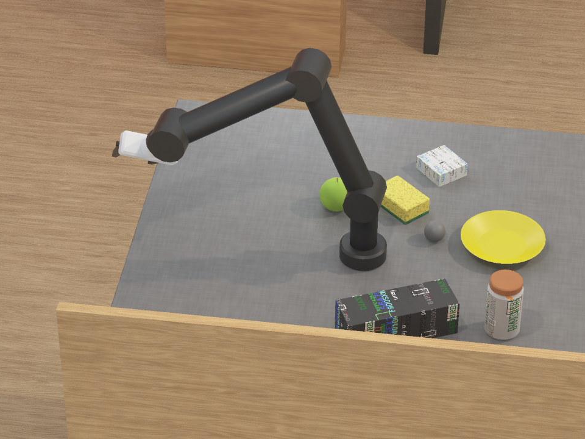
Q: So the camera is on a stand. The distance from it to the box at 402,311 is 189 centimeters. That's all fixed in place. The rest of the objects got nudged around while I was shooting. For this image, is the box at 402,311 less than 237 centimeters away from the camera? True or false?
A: true
